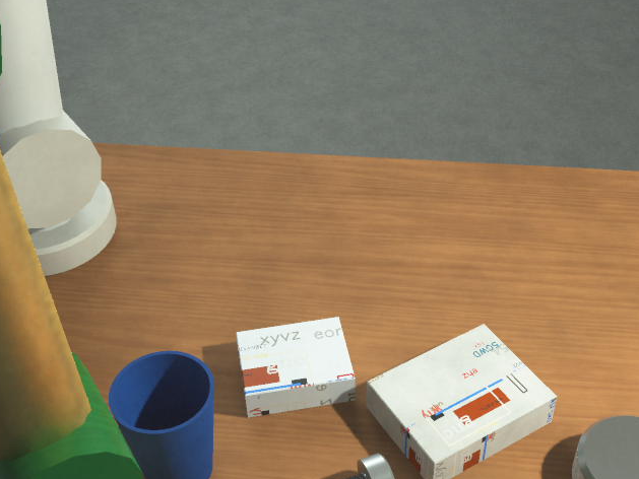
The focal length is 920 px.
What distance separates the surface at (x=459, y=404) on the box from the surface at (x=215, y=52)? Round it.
2.13 metres.
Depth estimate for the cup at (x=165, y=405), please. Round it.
0.71 metres.
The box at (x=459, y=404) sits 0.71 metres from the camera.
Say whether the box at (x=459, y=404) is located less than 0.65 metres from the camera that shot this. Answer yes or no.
No.
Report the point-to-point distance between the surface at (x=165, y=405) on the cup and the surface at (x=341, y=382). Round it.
0.14 metres.
